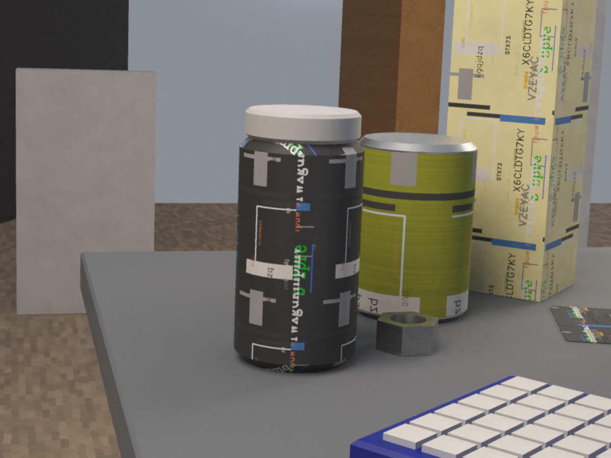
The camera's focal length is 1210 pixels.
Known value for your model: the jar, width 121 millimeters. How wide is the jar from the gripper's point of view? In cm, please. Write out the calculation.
Actual size = 12.1 cm (given)
There's nothing to calculate: the width is 12.1 cm.
